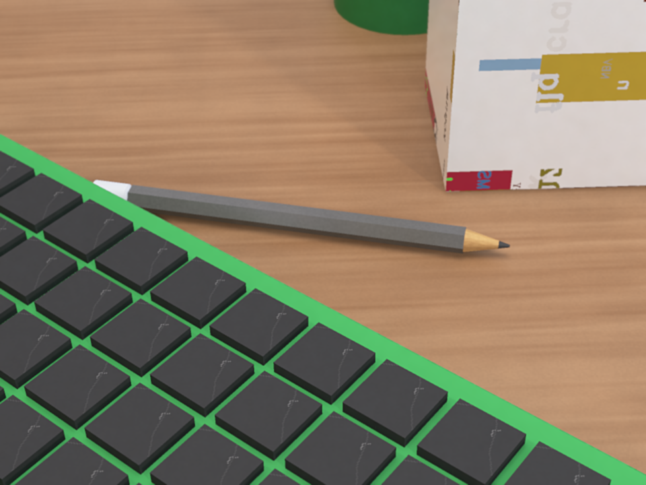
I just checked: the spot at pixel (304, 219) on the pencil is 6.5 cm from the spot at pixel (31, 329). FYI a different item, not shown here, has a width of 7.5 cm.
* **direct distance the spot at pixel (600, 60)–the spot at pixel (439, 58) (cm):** 3.9
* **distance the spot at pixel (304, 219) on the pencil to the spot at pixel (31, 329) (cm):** 6.5
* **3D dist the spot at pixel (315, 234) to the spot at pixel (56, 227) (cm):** 5.5
